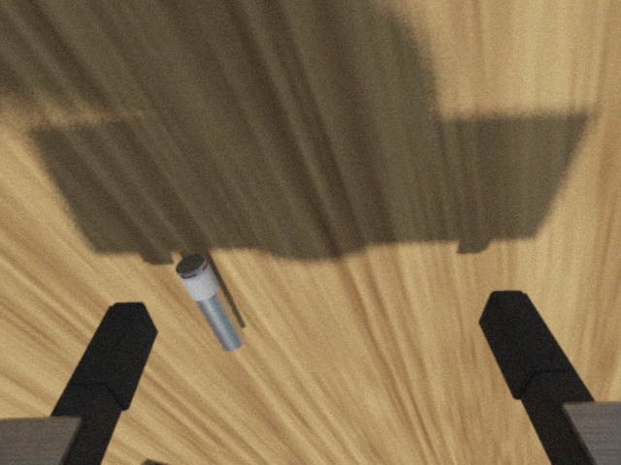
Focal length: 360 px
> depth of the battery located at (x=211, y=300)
125 millimeters.
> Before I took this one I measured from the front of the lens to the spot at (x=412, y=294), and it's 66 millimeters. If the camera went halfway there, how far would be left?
33 millimeters.
